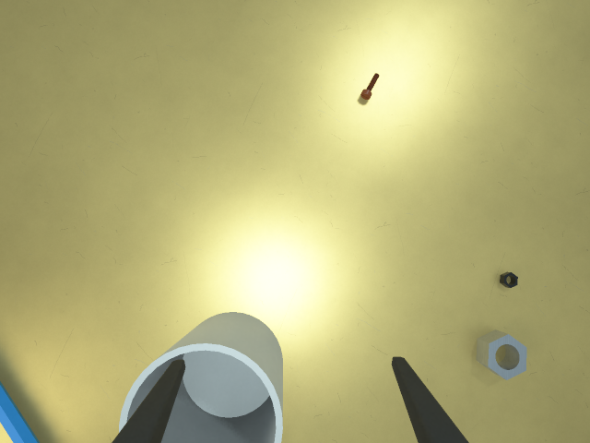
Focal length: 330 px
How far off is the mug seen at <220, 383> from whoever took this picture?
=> 0.22m
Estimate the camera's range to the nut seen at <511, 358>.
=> 0.22m
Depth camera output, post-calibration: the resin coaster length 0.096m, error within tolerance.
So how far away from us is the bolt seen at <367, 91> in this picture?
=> 0.24m
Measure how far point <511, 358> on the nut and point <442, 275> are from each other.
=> 0.07m
